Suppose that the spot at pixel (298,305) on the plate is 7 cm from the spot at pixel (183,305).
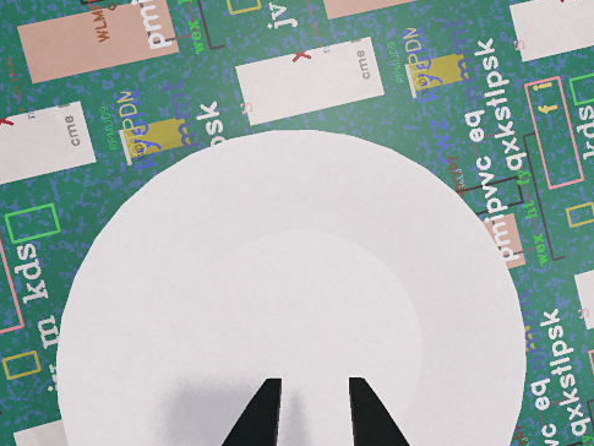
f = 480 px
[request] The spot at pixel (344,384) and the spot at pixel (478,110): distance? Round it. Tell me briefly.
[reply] 20 cm
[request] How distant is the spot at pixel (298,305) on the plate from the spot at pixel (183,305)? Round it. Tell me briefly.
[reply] No need to estimate: it's 7 cm.
